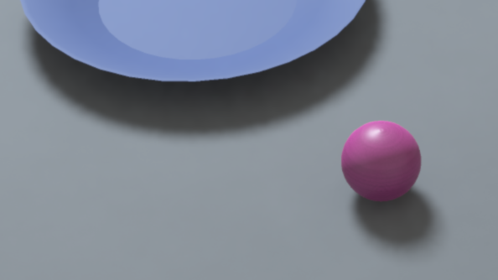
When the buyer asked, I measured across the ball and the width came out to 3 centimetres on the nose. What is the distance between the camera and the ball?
approximately 66.6 centimetres
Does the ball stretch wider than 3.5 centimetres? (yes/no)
no
